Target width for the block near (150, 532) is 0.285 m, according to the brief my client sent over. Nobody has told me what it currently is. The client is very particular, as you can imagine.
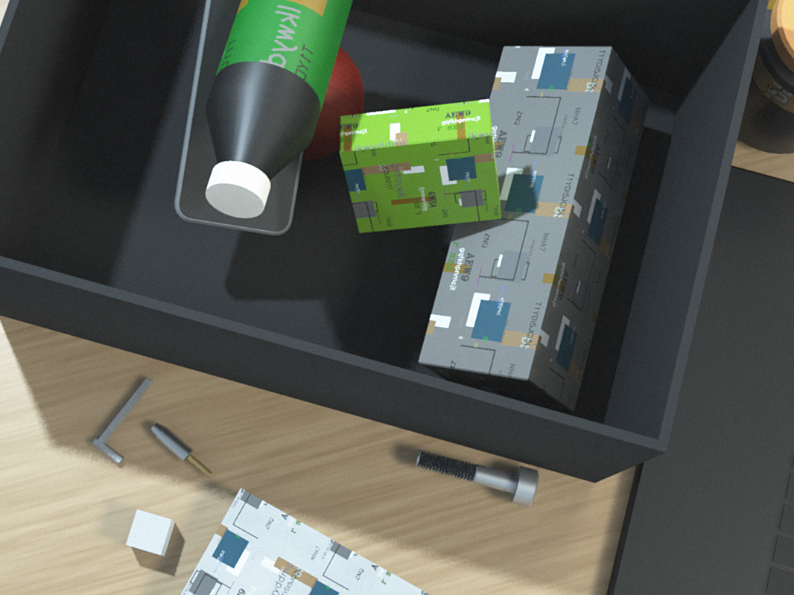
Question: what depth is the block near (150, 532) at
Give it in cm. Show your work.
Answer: True span ≈ 2.3 cm
Endpoints: (132, 527), (169, 538)
Span in pixels = √((169 − 132)² + (538 − 527)²) = 39 px
Focal length ≈ 1380 px
Distance = focal length × true span ÷ span in pixels = 1380 × 2.3 ÷ 39 = 81.4 cm
